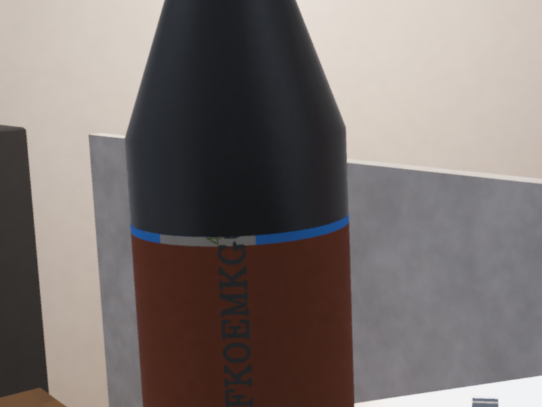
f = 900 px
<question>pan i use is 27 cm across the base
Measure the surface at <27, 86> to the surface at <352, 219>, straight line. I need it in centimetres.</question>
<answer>233.9</answer>
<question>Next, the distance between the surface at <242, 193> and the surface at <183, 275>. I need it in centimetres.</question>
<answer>2.6</answer>
